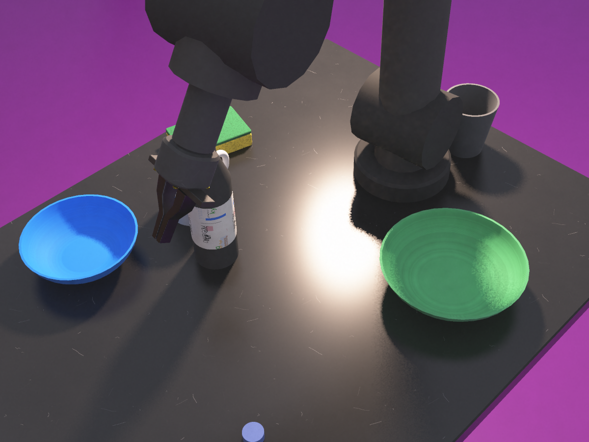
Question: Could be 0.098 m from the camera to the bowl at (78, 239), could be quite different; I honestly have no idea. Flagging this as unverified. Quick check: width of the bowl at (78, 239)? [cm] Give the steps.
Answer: Depth ≈ 104.2 cm
Edge pixels: (19, 251), (137, 228)
Apparent span = √((137 − 19)² + (251 − 228)²) = 120 px
Focal length ≈ 780 px
Real span = depth × apparent span ÷ focal length = 104.2 × 120 ÷ 780 = 16.0 cm
